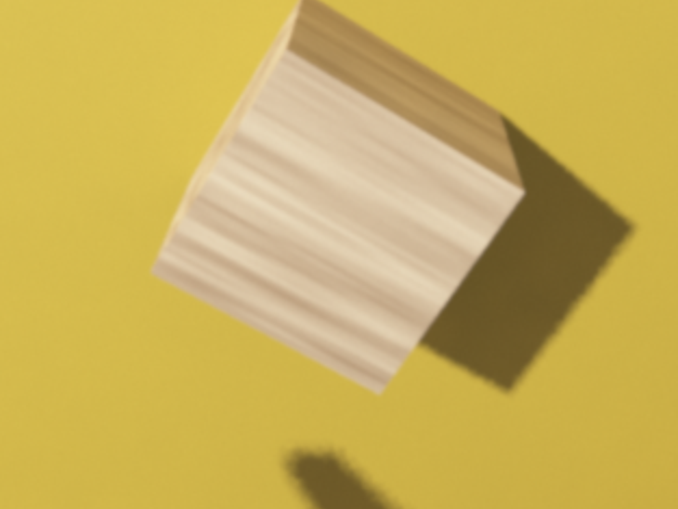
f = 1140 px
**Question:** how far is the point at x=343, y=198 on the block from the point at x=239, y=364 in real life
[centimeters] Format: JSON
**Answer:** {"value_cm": 5}

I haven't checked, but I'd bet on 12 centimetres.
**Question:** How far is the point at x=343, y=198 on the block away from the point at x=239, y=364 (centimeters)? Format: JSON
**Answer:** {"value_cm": 5}

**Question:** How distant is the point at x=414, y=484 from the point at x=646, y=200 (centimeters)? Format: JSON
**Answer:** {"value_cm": 5.5}

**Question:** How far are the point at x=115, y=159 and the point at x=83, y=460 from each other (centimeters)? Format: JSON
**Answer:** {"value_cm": 4.7}

